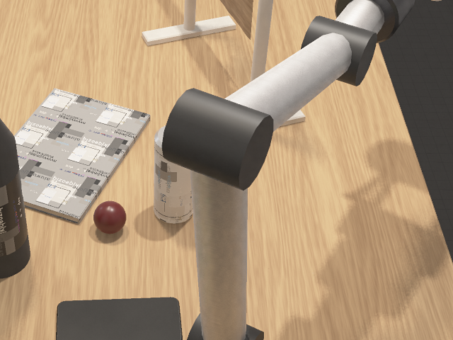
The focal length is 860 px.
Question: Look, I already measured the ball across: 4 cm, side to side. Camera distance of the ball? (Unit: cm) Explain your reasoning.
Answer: Real size ≈ 4.0 cm (from the question)
Opposite edges: (98, 228), (121, 205)
Size in pixels = √((121 − 98)² + (228 − 205)²) = 33 px
Distance from the camera = focal length × real size / size in pixels = 860 × 4.0 / 33 = 104.2 cm
